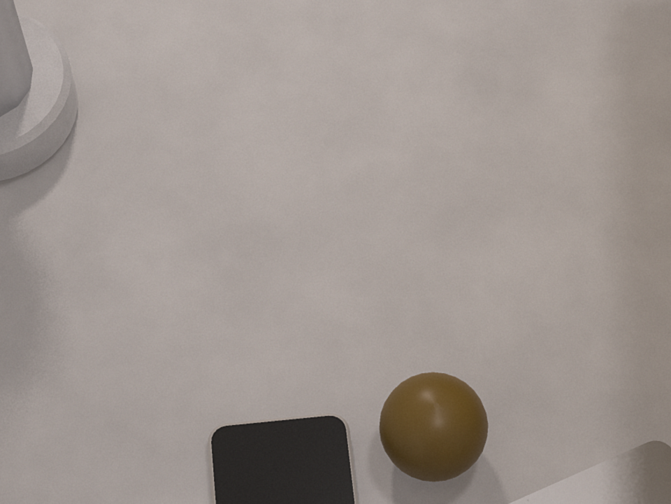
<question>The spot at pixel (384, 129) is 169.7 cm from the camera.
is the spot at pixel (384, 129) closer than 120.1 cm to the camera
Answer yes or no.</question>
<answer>no</answer>
